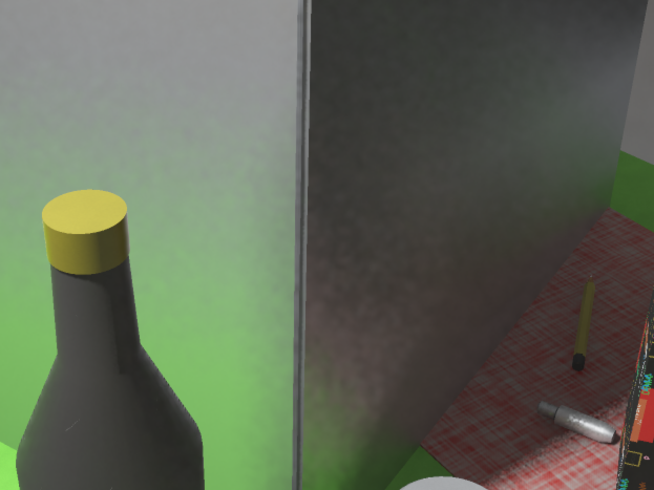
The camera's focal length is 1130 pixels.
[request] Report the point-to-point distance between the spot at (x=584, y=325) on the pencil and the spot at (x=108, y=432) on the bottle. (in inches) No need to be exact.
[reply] Roughly 19 inches.
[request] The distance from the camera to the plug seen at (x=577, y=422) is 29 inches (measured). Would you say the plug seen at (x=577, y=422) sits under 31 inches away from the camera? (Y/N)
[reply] Y
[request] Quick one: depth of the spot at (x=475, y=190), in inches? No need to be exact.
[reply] 26 inches from the camera.
